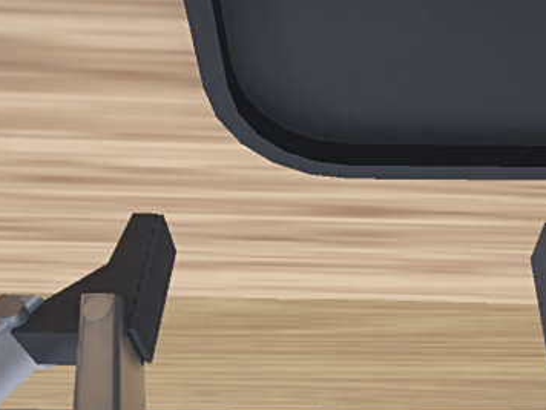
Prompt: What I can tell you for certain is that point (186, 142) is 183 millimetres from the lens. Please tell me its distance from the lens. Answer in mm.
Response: 183 millimetres.

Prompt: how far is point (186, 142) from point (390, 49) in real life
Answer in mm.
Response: ~64 millimetres.

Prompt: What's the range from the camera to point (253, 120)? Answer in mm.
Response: ~163 millimetres.

